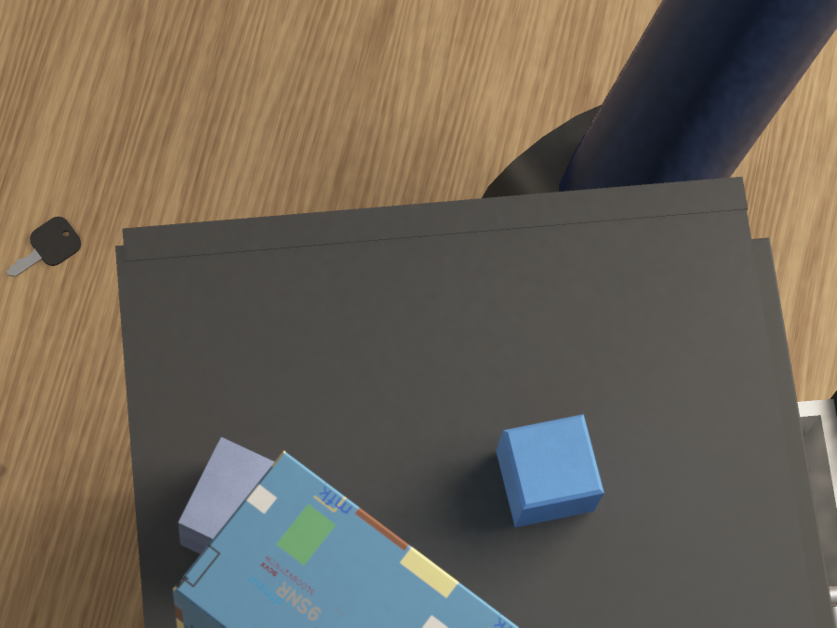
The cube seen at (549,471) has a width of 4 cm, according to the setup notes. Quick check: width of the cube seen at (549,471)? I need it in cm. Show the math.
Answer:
Physical size = 4.0 cm (from the question)
So the width is 4.0 cm.
